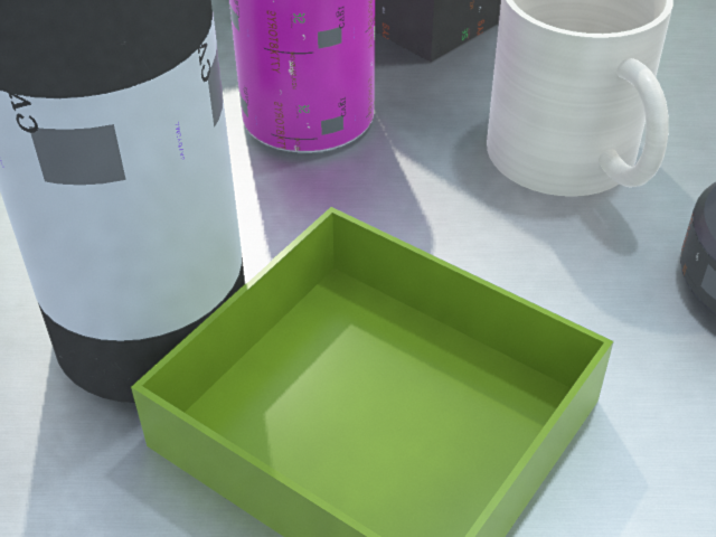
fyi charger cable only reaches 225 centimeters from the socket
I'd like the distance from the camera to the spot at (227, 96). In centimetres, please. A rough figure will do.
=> 58 centimeters.
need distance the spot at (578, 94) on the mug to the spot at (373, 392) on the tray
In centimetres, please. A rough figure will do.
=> 17 centimeters.
